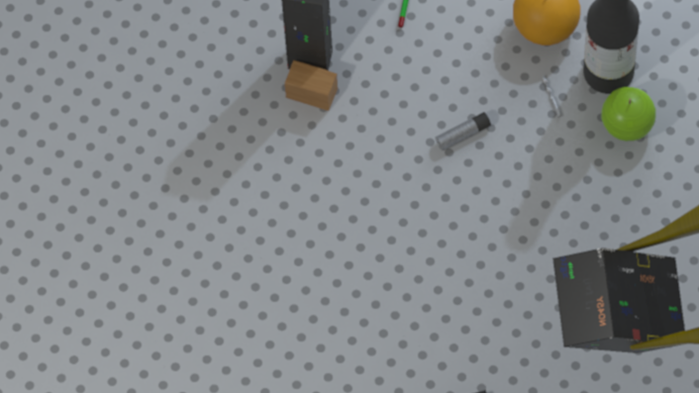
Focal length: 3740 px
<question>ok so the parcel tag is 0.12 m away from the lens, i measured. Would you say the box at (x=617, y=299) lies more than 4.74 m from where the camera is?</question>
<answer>No.</answer>
